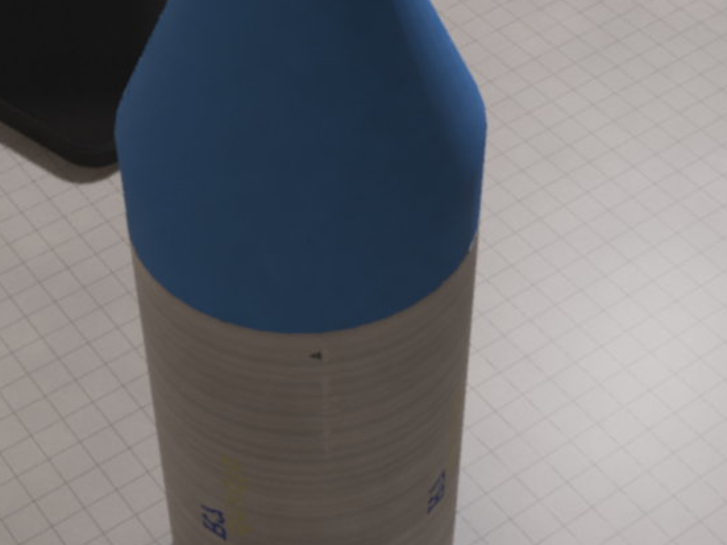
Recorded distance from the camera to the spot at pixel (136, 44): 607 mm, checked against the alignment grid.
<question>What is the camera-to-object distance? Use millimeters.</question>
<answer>607 mm</answer>
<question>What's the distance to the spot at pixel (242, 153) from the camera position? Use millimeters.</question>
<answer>309 mm</answer>
